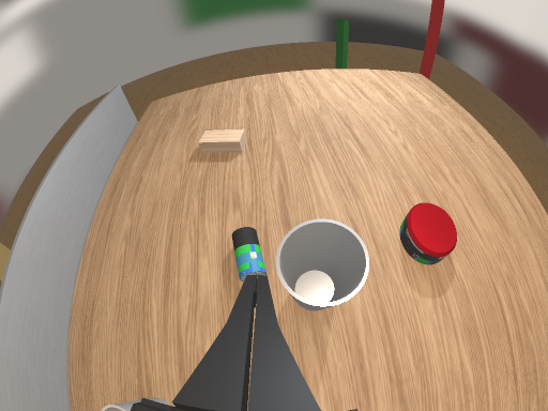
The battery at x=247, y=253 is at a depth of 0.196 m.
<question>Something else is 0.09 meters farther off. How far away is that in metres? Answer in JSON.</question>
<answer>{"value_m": 0.286}</answer>
